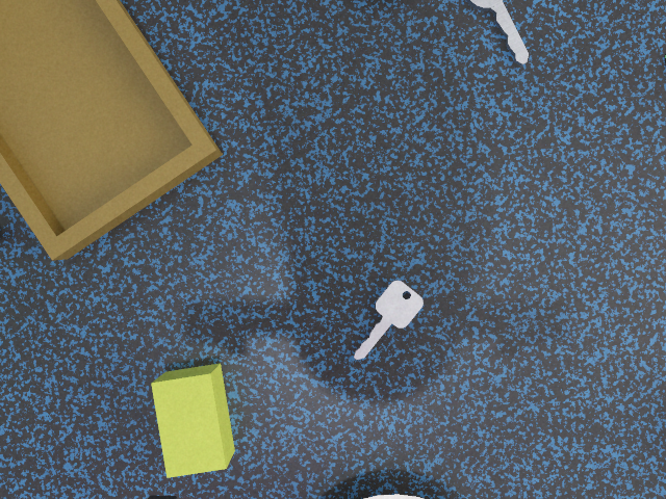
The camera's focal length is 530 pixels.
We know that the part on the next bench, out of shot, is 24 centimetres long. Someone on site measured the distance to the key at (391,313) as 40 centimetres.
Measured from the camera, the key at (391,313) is 40 centimetres away.
